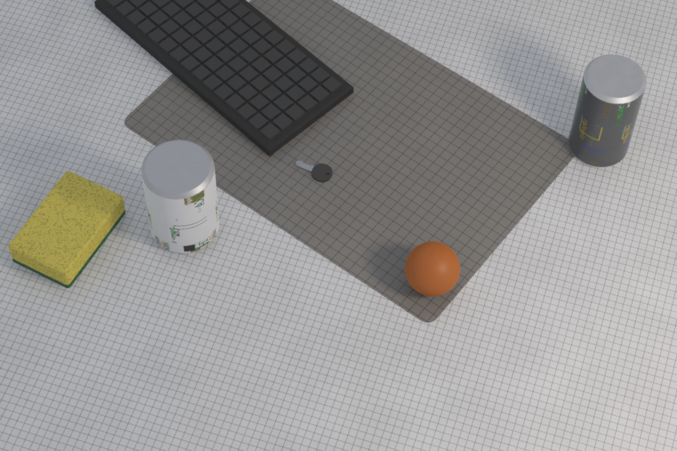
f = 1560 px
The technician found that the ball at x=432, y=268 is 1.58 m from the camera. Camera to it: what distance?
1.58 m.
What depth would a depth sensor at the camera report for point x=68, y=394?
Approximately 1.56 m.
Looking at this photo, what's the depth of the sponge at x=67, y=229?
Approximately 1.63 m.
